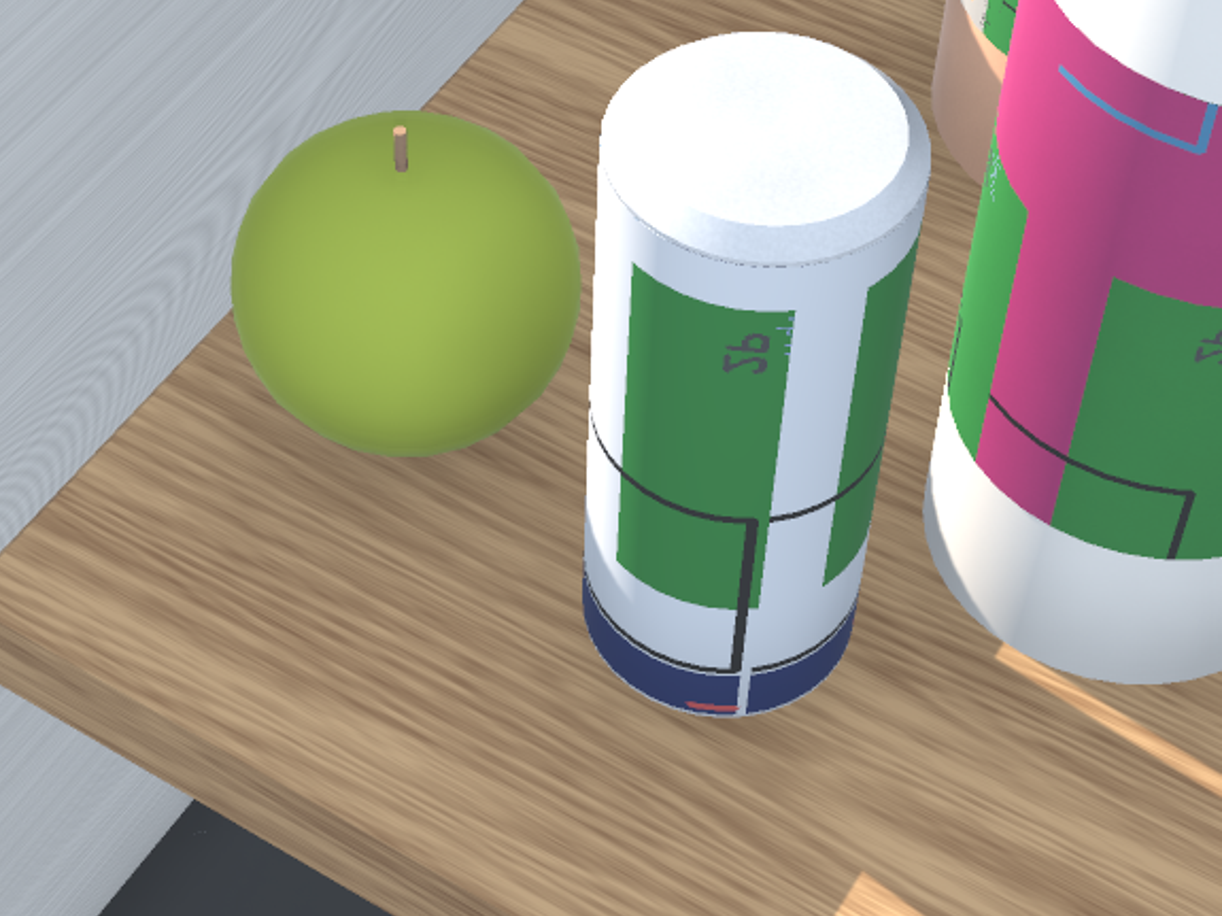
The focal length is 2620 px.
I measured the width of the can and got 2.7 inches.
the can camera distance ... 22.3 inches
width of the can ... 2.7 inches
